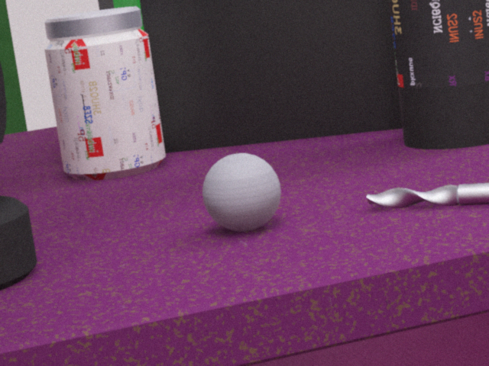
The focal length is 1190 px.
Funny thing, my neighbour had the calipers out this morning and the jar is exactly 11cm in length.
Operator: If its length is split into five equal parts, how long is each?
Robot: 2.2cm
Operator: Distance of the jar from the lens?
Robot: roughly 77.5cm
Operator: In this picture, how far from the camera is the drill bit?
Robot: roughly 58.9cm
